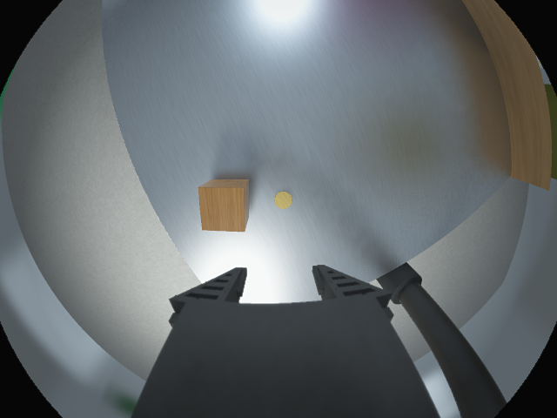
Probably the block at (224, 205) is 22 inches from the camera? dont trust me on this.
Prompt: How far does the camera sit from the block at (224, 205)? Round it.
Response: about 8 inches

